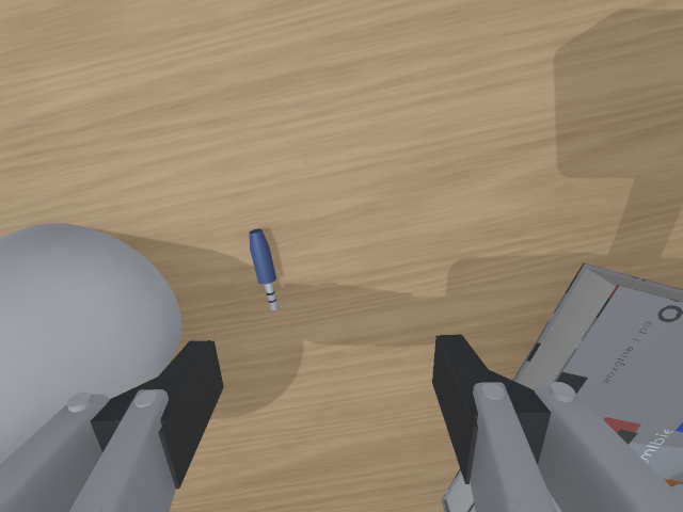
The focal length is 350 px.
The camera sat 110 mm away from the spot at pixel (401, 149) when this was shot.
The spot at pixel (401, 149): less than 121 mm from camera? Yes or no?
Yes
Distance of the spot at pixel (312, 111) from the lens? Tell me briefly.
The camera is separated from the spot at pixel (312, 111) by 105 mm.
